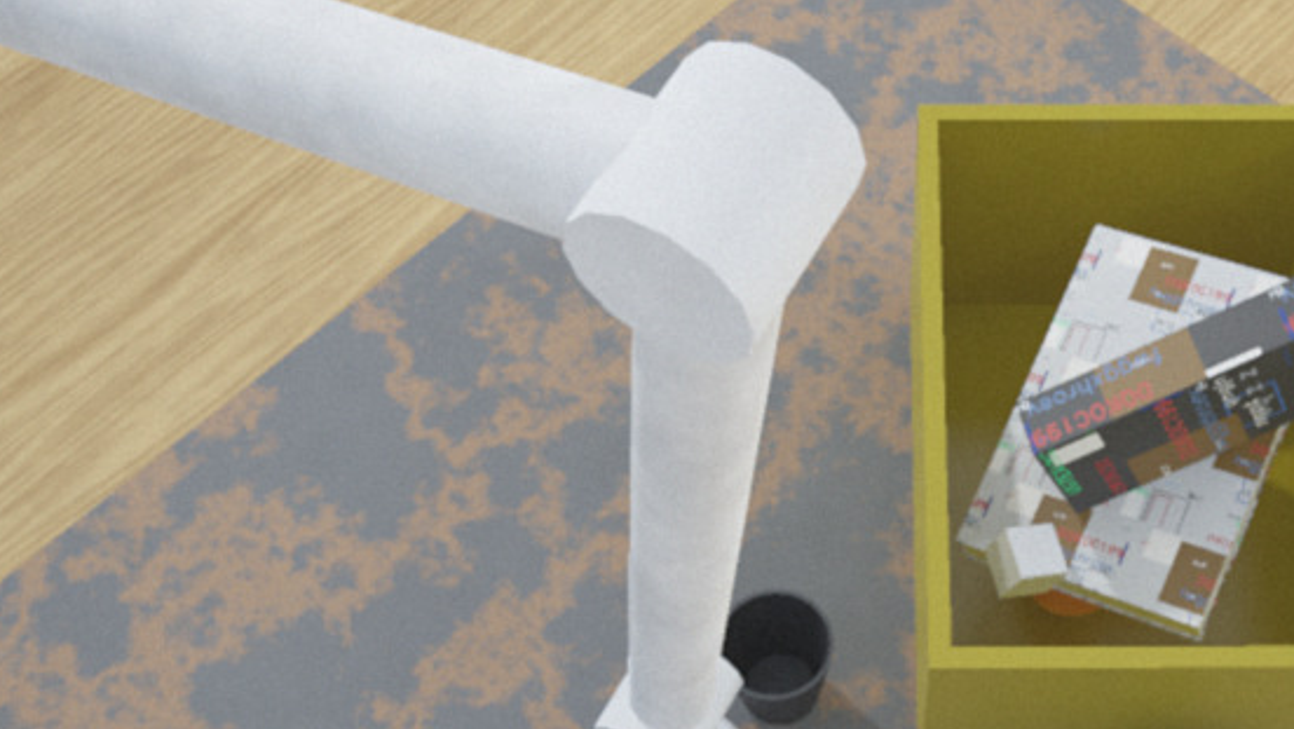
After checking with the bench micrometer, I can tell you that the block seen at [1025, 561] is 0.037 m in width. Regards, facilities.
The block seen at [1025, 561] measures 0.037 m across.
